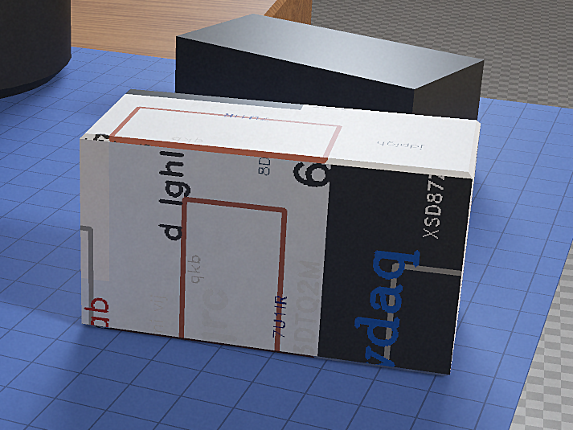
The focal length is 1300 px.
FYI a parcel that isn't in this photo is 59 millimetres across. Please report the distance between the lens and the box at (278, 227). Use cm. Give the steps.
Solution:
Actual span ≈ 4.5 cm
Edges: (254, 348), (283, 103)
Span in pixels = √((283 − 254)² + (348 − 103)²) = 247 px
Distance = focal length × actual span / span in pixels = 1300 × 4.5 / 247 = 23.7 cm
